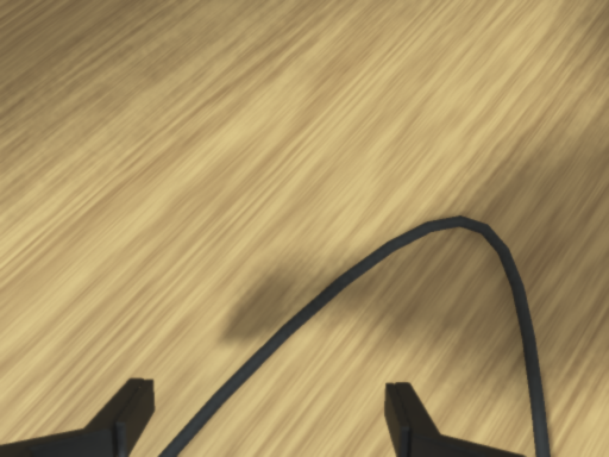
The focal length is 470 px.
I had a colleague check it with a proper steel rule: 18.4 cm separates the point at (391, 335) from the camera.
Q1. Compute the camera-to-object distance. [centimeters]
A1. 18.4

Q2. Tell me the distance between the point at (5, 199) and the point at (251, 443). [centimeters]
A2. 13.7

